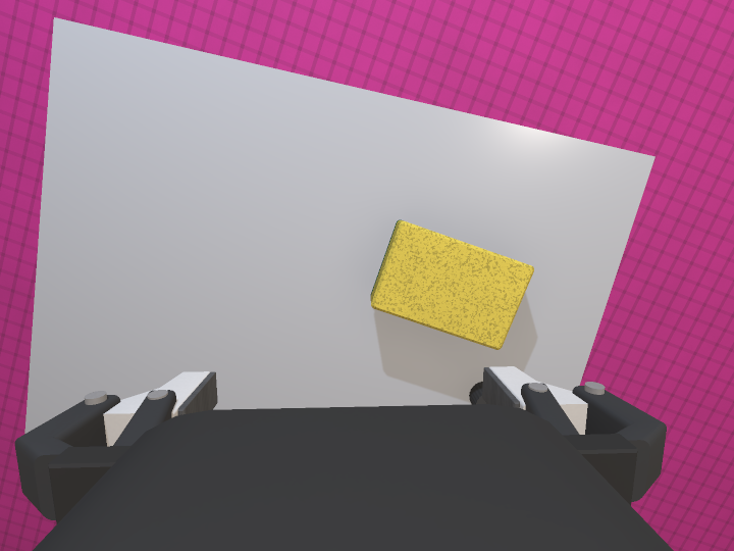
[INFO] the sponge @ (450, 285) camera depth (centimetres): 26.2
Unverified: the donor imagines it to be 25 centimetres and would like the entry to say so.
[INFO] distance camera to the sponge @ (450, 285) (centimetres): 26.2
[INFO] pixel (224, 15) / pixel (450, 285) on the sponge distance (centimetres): 23.9
